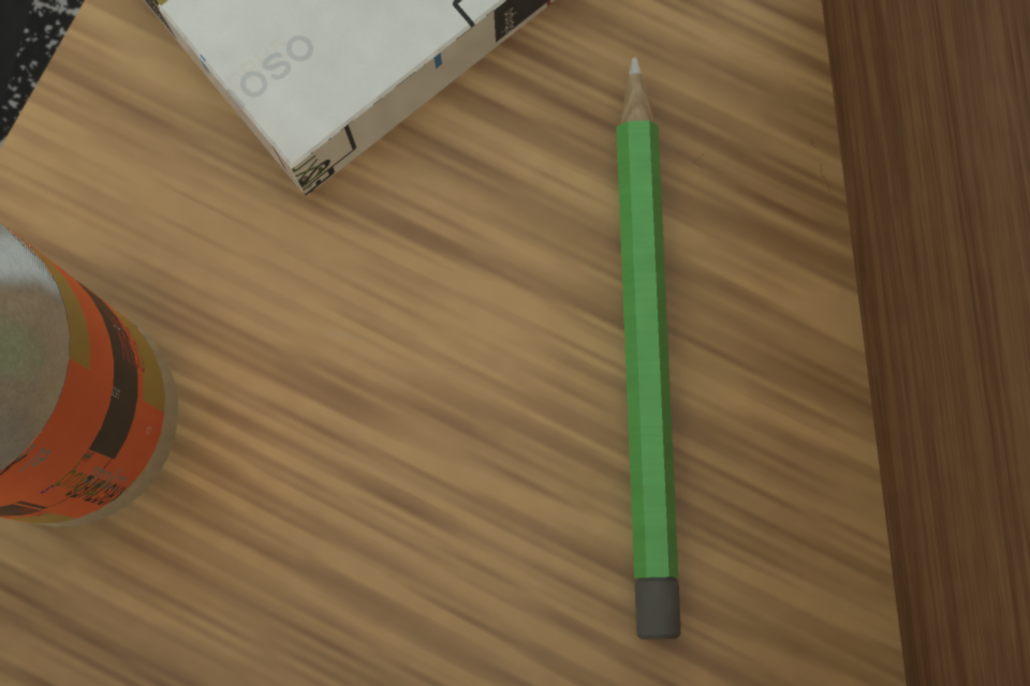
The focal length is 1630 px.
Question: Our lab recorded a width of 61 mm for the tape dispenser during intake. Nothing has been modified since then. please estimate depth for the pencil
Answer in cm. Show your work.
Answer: Physical span ≈ 1.0 cm
Edge pixels: (626, 349), (667, 347)
Span in the image = √((667 - 626)² + (349 - 347)²) = 41 px
Distance from the camera = focal length × physical span / span in the image = 1630 × 1.0 / 41 = 39.8 cm
